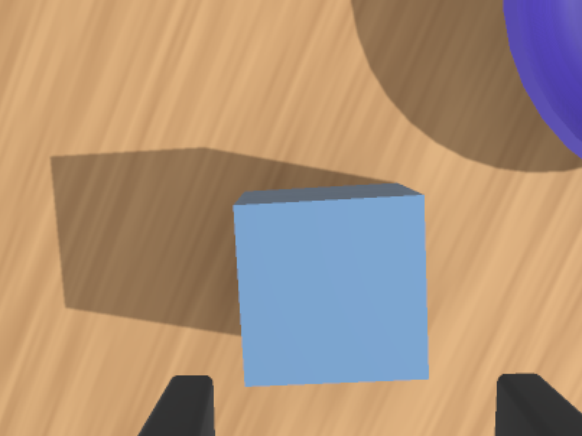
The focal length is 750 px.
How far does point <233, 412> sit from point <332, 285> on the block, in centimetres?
approx. 6.7 centimeters
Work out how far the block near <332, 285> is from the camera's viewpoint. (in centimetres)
approx. 16.8 centimeters
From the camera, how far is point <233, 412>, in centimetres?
approx. 21.5 centimeters
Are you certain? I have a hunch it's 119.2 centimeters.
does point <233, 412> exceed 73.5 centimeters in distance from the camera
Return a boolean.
false
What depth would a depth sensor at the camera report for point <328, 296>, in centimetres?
approx. 16.8 centimeters
